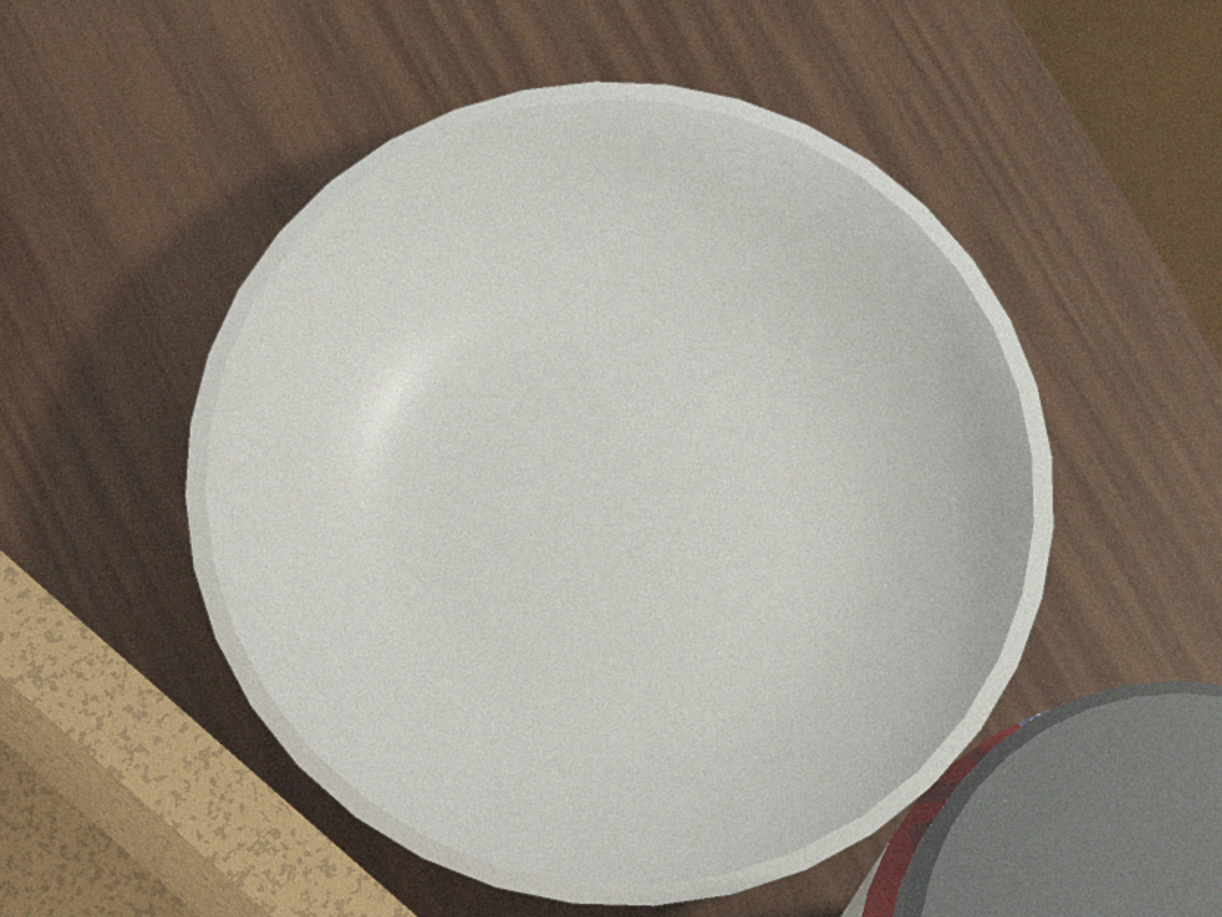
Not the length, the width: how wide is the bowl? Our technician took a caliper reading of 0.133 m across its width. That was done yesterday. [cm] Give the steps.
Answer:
Actual size = 13.3 cm (from the question)
So the width is 13.3 cm.
